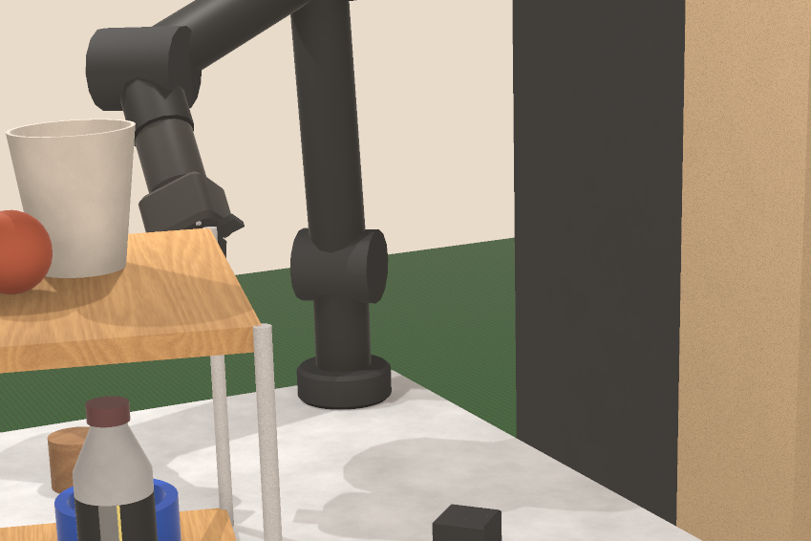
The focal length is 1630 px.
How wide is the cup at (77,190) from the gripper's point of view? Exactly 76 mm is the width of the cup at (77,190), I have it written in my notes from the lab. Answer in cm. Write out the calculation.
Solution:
True size ≈ 7.6 cm (from the question)
There's nothing to calculate: the width is 7.6 cm.
